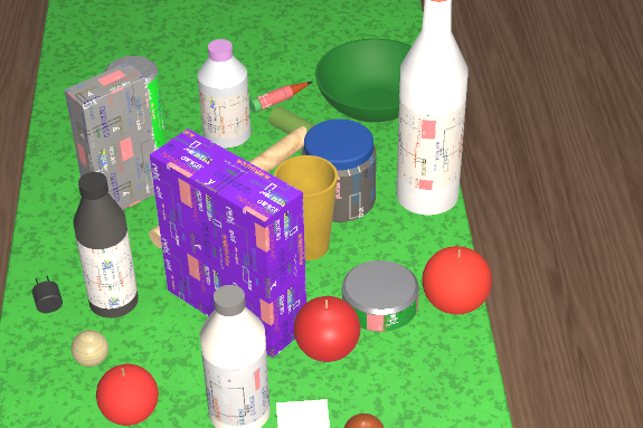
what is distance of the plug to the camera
146 centimetres
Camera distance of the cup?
146 centimetres
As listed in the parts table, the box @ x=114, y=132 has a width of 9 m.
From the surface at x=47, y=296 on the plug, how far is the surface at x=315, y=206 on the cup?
32 centimetres
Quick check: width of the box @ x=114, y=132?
That 9 m doesn't fit this picture. I'd estimate 9 centimetres.
